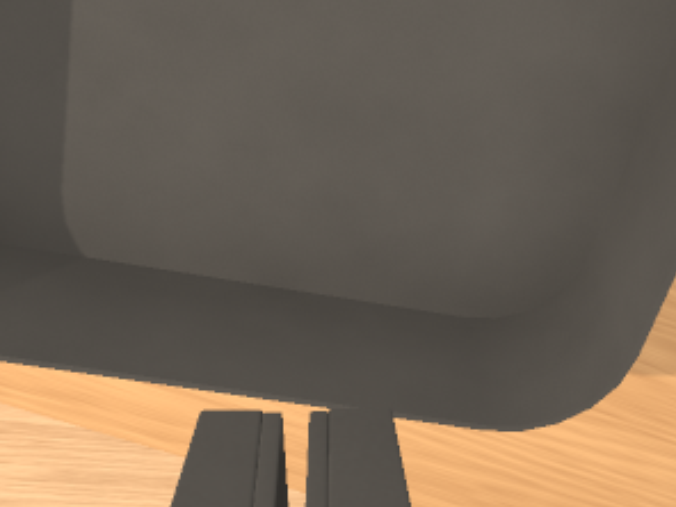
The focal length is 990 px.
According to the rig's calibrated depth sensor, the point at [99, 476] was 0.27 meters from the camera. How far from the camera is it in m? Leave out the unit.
0.27
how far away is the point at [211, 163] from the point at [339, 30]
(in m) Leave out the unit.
0.041
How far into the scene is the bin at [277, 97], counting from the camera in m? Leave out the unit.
0.206
